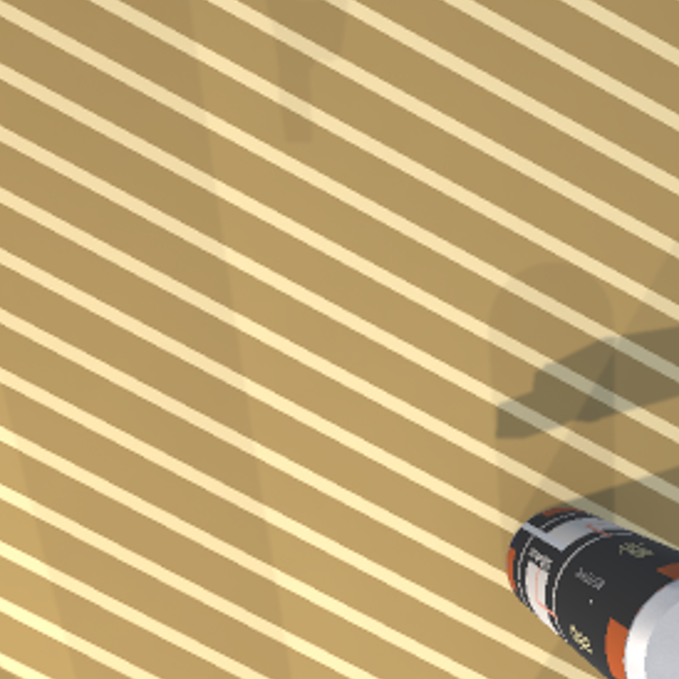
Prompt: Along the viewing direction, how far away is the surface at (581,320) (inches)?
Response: 14.9 in

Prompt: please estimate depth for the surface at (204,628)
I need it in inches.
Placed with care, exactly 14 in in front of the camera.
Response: 14 in

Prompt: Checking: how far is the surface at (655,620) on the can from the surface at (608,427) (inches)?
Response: 5.8 in

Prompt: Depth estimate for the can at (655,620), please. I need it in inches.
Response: 9.4 in

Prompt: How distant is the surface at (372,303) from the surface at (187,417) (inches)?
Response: 4 in

